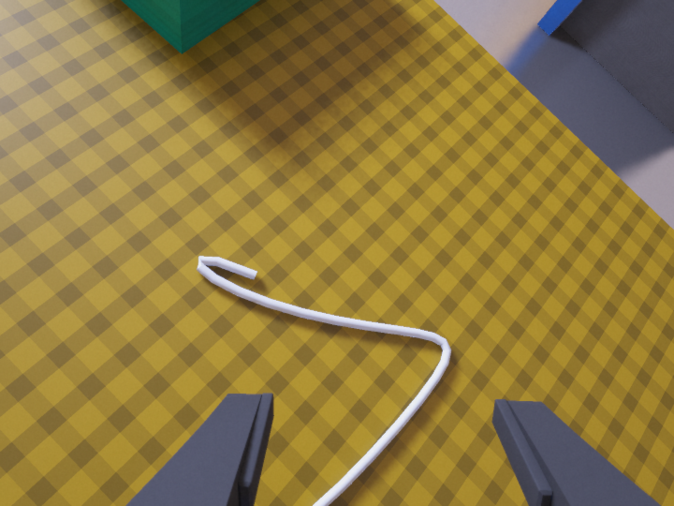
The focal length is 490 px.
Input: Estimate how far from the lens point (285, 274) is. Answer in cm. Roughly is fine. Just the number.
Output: 23
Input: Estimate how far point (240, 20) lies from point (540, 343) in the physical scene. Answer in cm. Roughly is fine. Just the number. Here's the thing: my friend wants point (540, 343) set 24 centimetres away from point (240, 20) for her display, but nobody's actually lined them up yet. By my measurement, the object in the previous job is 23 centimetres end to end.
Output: 23
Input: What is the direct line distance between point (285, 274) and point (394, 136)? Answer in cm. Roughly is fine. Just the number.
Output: 10
